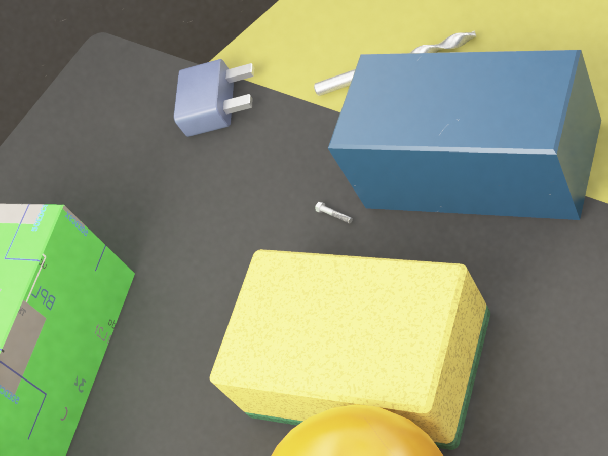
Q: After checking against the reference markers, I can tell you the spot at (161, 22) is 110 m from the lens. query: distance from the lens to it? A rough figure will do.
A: Roughly 0.86 m. The 110 m figure must have the wrong number or unit.
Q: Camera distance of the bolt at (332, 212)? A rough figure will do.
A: 0.51 m.
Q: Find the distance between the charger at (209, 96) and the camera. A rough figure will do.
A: 0.57 m.
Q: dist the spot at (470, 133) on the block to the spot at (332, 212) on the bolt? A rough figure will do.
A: 0.09 m.
